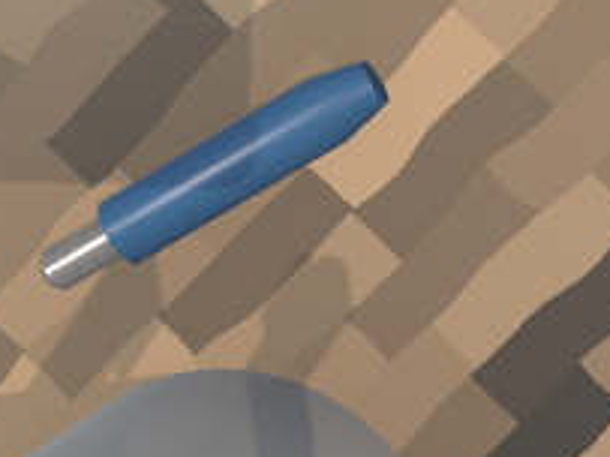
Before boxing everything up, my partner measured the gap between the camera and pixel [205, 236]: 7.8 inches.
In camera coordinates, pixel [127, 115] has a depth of 7.7 inches.
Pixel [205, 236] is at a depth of 7.8 inches.
